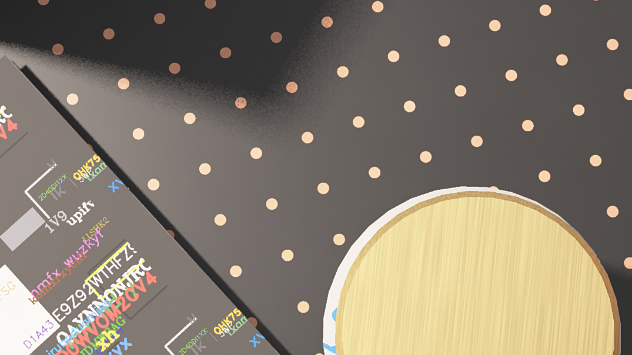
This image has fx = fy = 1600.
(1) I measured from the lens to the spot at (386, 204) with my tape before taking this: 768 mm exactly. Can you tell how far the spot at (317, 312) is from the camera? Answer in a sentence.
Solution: The range from the camera to the spot at (317, 312) is 761 mm.
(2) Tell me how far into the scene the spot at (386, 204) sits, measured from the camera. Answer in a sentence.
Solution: The camera is separated from the spot at (386, 204) by 768 mm.
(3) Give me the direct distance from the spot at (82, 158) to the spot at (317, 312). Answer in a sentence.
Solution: The direct distance between the spot at (82, 158) and the spot at (317, 312) works out to 133 mm.
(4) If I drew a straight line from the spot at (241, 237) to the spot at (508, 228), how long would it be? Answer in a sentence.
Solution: Measured in 3D, the distance from the spot at (241, 237) to the spot at (508, 228) is 196 mm.
